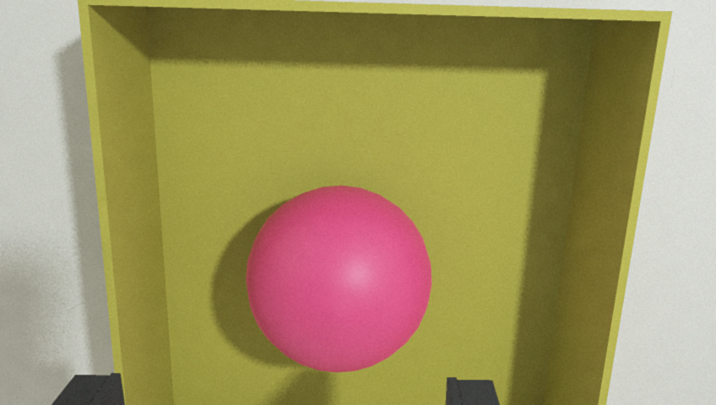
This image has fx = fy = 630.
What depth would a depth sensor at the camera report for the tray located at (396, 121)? The z-distance from the camera to the tray located at (396, 121) is 210 mm.
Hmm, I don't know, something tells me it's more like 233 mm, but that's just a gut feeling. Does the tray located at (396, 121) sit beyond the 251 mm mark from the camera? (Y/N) N
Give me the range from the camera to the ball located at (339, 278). The ball located at (339, 278) has a depth from the camera of 167 mm.
